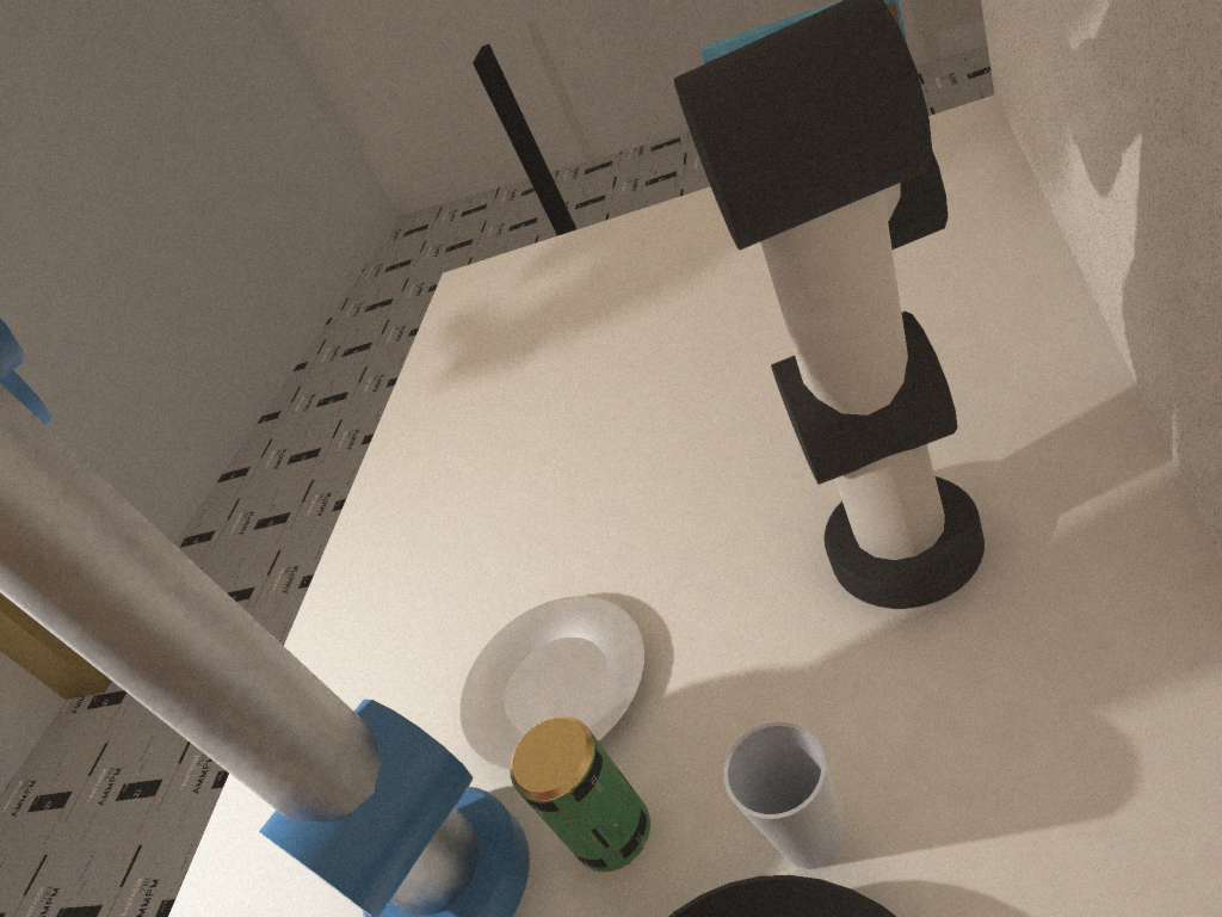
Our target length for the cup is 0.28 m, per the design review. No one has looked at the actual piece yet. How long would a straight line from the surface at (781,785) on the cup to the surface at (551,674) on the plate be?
0.272 m

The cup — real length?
0.101 m

